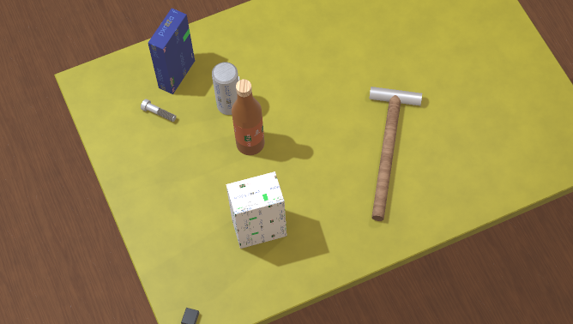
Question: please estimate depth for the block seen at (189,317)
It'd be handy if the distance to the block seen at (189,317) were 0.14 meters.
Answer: ~2.33 meters

